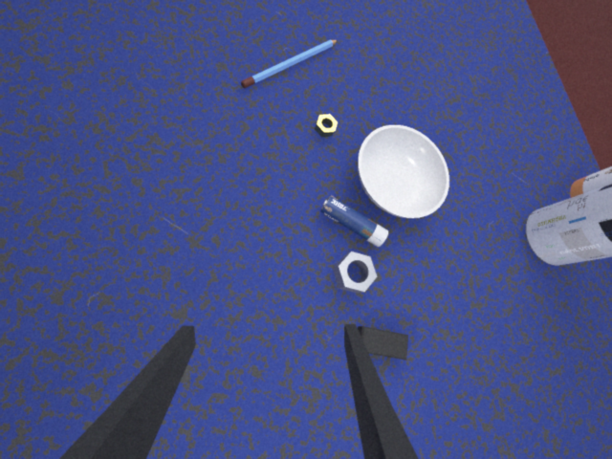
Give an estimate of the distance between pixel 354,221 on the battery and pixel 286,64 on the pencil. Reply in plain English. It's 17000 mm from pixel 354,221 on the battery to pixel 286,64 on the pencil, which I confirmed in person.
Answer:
Roughly 181 mm. The 17000 mm figure must have the wrong number or unit.
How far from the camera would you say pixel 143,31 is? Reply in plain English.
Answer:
The camera is 317 mm from pixel 143,31.
